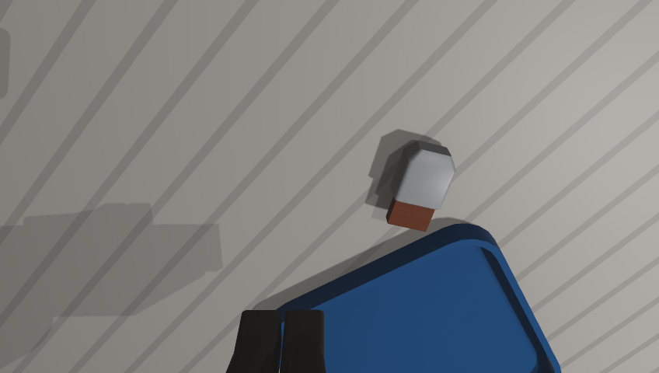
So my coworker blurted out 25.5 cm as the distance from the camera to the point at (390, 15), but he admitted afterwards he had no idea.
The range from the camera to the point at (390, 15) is 23.1 cm.
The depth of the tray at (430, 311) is 30.8 cm.
